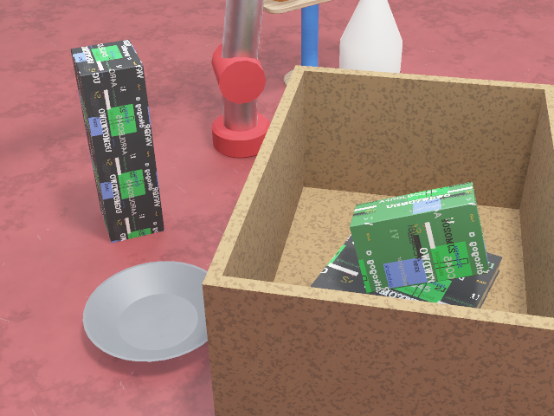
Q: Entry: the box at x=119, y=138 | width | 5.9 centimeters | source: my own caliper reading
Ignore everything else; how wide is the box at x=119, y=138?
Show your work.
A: Real span ≈ 5.9 cm (your figure)
Answer: 5.9 cm
